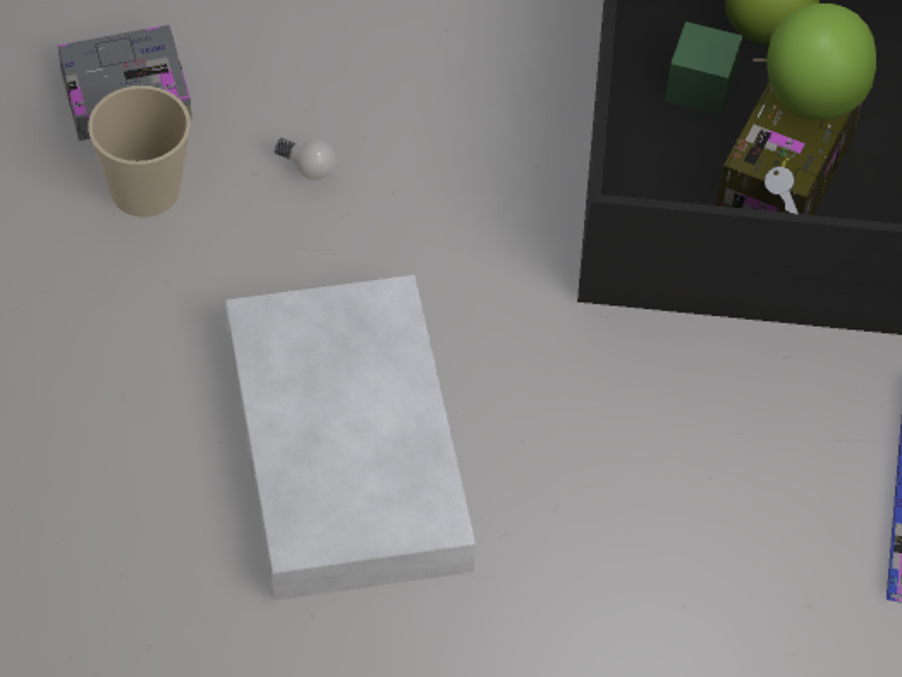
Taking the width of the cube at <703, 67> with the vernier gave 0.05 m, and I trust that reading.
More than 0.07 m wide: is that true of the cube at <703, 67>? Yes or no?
No
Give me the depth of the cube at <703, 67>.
2.04 m from the camera.
